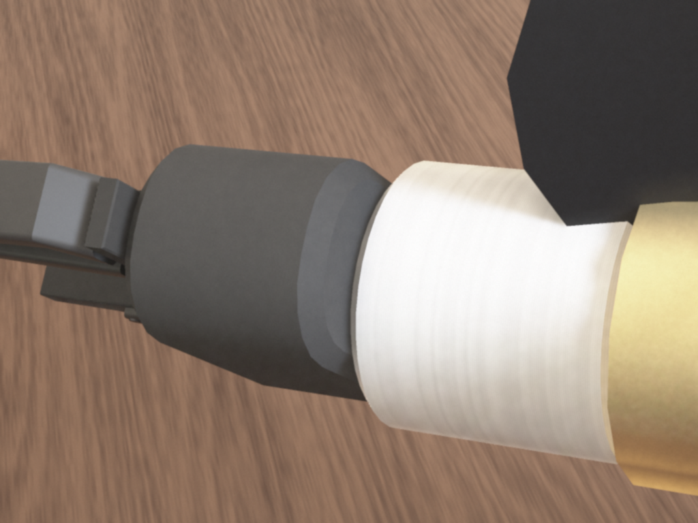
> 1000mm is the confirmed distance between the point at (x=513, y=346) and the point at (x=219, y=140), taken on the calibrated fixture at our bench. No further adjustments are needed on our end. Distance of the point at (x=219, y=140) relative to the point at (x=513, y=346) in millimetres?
1000
